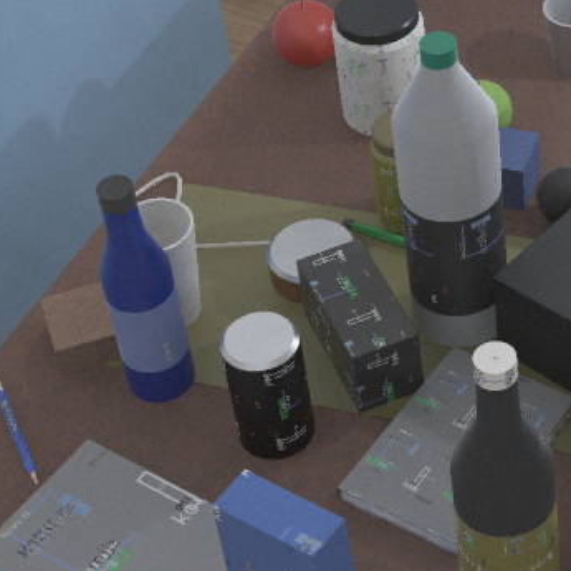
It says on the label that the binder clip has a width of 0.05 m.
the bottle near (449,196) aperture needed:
0.08 m
